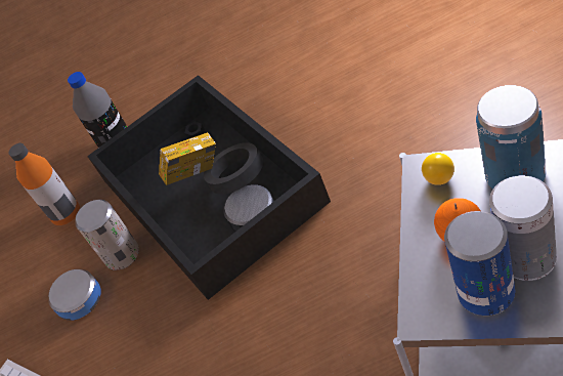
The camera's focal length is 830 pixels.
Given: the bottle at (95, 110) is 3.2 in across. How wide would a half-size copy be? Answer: 1.6 in
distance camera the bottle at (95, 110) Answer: 73.8 in
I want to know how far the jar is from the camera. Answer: 47.4 in
